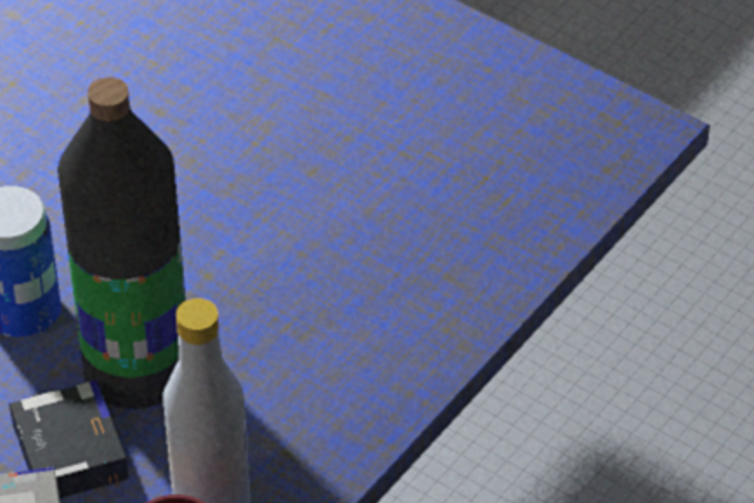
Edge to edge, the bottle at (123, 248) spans 8 centimeters.
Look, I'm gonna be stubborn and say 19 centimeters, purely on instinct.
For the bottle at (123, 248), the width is 8 centimeters.
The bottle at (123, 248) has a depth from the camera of 206 centimeters.
